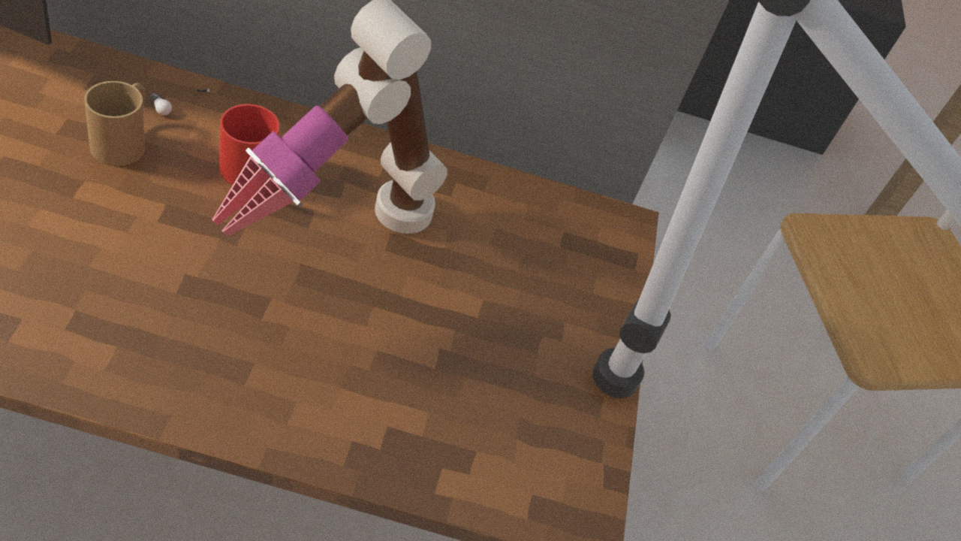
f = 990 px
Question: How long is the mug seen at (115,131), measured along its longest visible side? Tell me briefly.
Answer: Somewhere around 12 centimeters.

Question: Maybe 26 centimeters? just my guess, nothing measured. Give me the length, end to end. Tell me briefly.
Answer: About 12 centimeters.

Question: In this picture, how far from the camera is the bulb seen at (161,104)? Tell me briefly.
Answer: About 156 centimeters.

